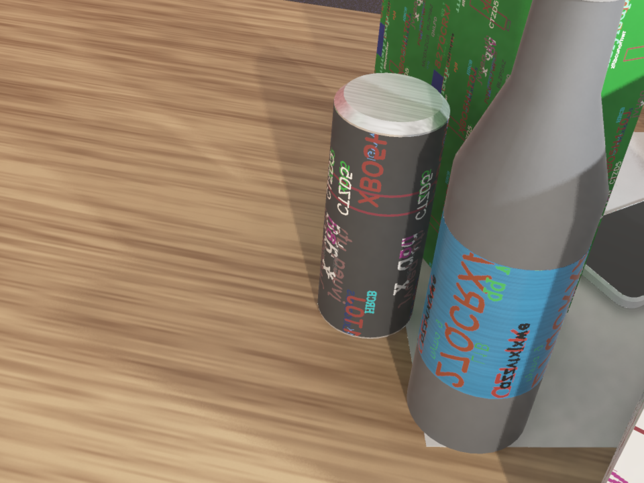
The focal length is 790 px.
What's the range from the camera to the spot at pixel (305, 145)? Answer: approximately 56.9 centimeters
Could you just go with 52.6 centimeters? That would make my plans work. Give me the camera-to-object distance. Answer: approximately 56.9 centimeters
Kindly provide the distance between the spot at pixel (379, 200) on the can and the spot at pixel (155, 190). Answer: approximately 20.6 centimeters
